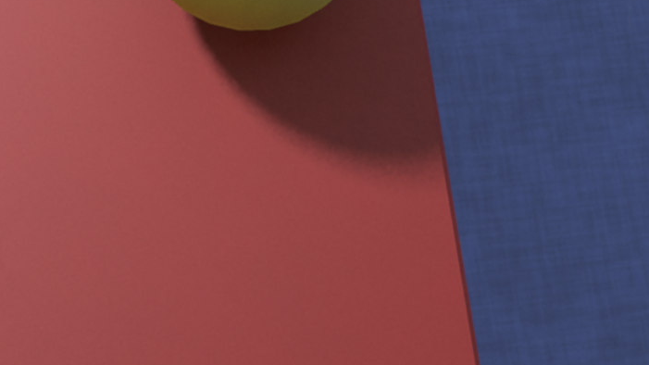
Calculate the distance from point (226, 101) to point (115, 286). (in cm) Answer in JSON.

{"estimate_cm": 7.6}

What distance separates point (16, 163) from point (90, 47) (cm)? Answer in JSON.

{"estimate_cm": 4.9}

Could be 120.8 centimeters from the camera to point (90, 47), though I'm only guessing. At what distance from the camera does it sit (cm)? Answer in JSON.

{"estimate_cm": 75.9}

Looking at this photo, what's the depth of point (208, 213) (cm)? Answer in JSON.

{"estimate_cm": 74.4}

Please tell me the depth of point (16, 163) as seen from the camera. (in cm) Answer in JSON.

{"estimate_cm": 74.4}

